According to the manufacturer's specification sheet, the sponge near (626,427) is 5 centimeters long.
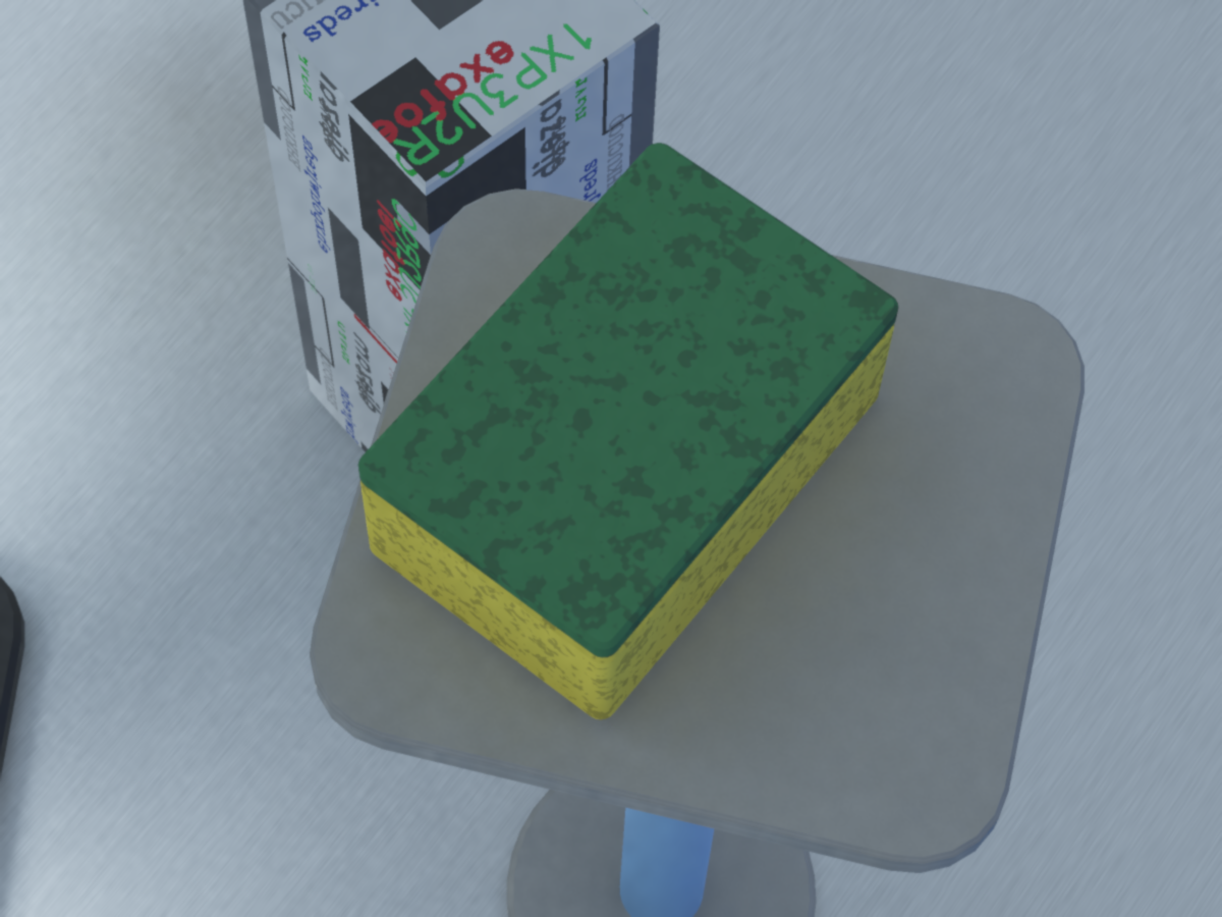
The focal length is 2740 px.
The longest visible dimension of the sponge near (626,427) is 5 centimeters.
